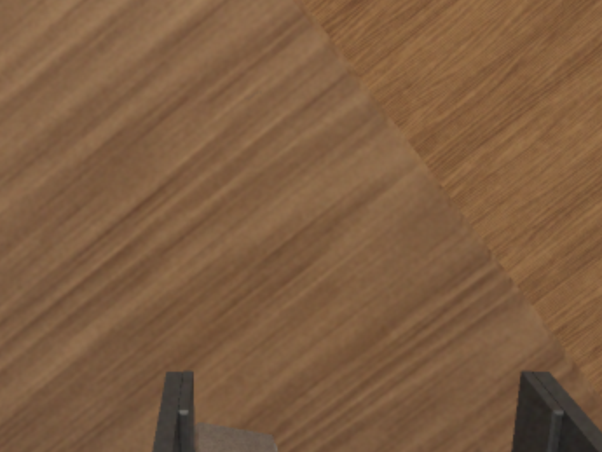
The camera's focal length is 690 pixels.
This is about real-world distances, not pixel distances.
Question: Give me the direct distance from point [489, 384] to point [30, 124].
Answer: 127 mm

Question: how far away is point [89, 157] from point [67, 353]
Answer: 47 mm

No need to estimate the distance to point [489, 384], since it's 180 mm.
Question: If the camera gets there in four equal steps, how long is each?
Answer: 45 mm

